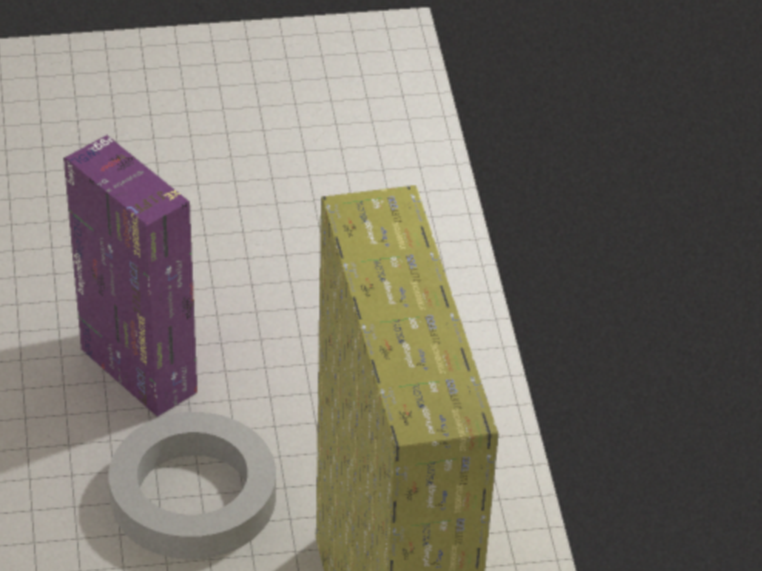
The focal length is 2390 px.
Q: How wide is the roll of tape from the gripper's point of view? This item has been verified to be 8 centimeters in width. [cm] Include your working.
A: Real size ≈ 8.0 cm (as stated)
No estimate is needed, so the answer is 8.0 cm.
